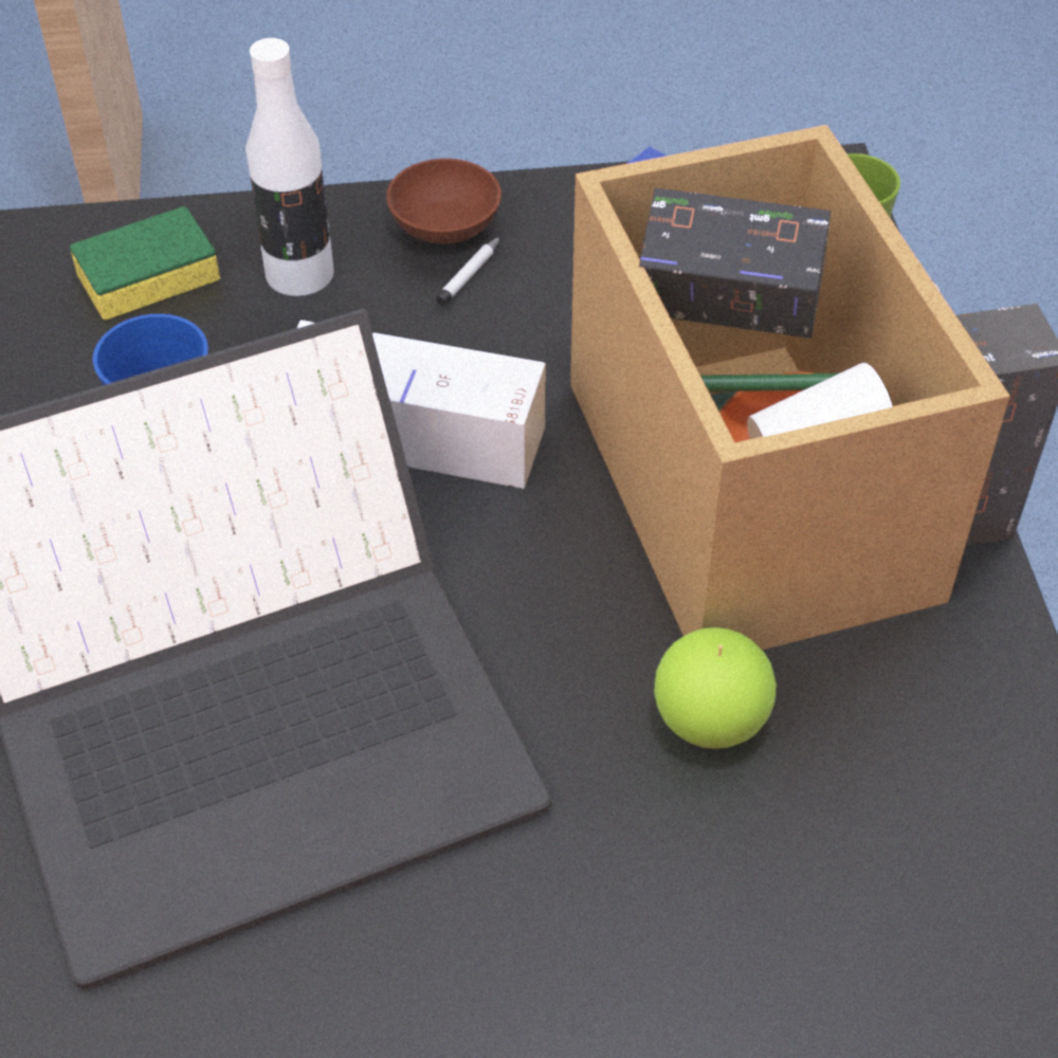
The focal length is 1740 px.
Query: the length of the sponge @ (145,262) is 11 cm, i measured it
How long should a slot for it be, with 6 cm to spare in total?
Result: 17 cm
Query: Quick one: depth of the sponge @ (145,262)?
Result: Roughly 145 cm
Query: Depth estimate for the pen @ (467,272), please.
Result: Roughly 148 cm
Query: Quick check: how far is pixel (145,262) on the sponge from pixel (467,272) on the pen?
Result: Roughly 27 cm
